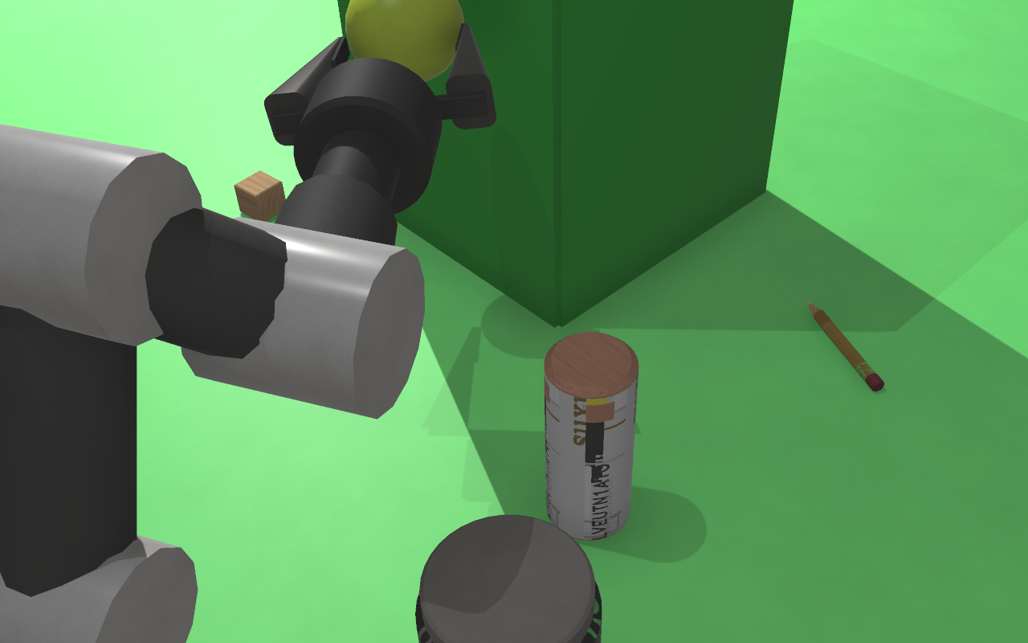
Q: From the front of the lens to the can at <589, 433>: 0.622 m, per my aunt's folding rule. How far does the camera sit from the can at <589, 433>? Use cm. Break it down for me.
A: Depth = 62.2 cm (given)
So the depth is 62.2 cm.
